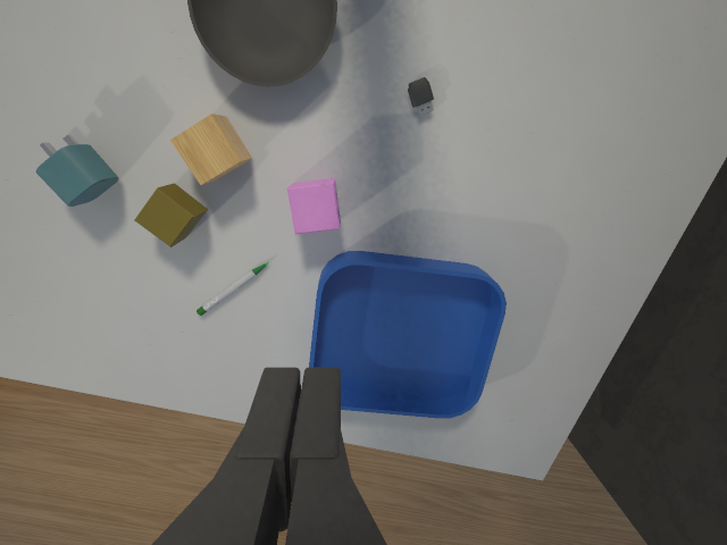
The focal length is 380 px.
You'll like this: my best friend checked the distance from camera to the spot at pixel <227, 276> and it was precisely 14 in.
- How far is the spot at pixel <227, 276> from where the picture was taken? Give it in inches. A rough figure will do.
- The depth is 14 in.
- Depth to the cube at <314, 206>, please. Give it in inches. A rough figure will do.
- The camera is 12 in from the cube at <314, 206>.
